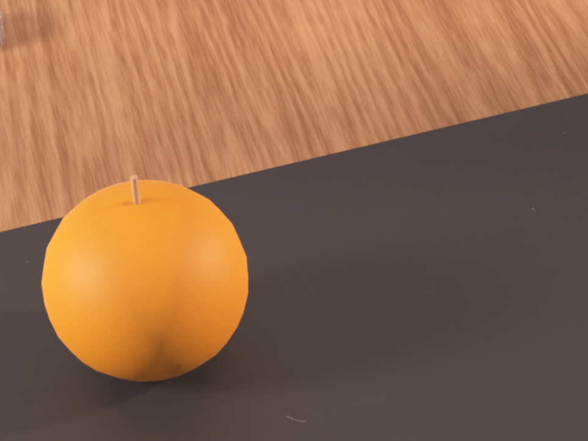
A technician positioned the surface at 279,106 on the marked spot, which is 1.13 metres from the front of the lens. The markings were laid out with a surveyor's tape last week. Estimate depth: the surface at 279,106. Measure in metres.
1.13 metres

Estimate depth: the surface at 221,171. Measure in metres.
1.083 metres

